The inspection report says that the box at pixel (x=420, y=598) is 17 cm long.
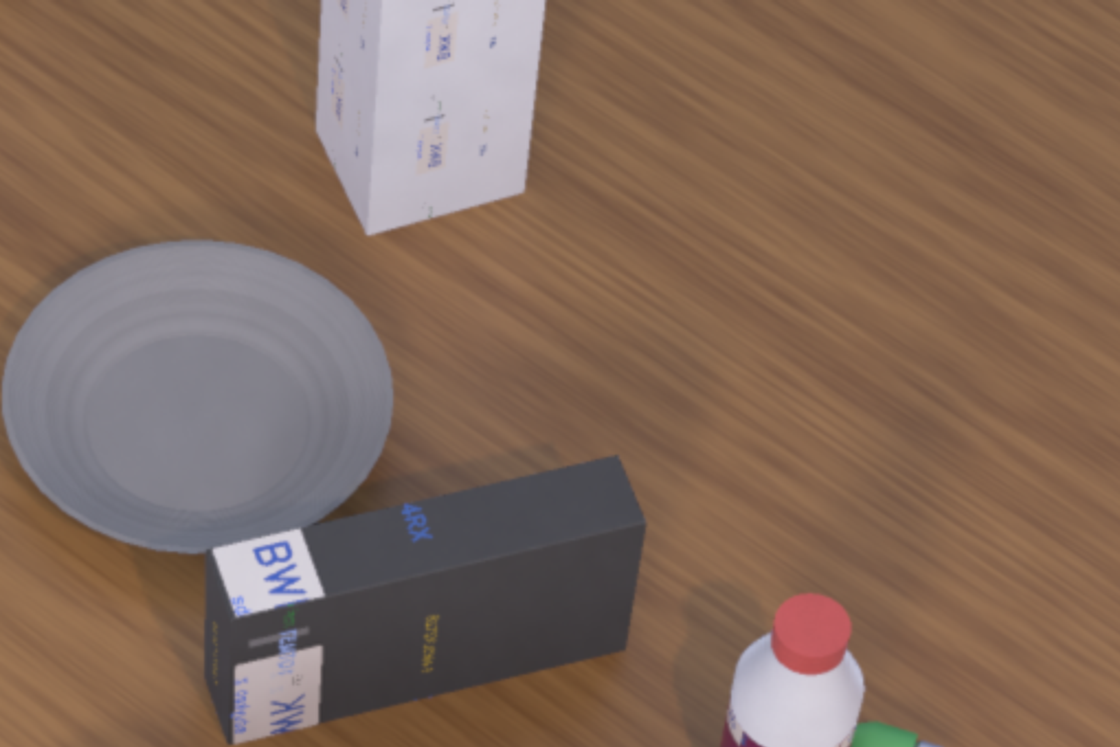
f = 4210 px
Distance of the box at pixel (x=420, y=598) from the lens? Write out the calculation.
Actual size: about 17.0 cm (from the question)
Edges: (205, 650), (641, 549)
Size in the image = sqrt((641 - 205)^2 + (650 - 549)^2) = 448 px
Depth = focal length * actual size / size in the image = 4210 * 17.0 / 448 = 159.8 cm
